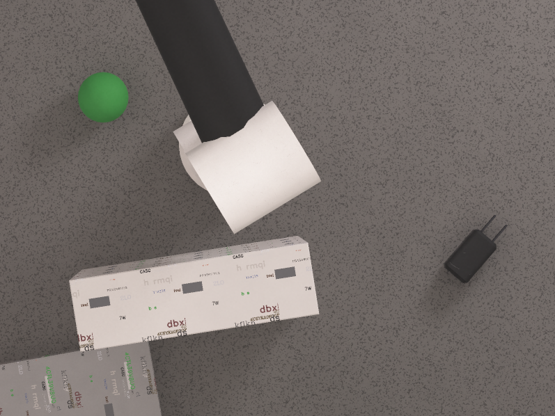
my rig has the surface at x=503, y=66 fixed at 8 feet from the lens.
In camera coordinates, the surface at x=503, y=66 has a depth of 8 feet.
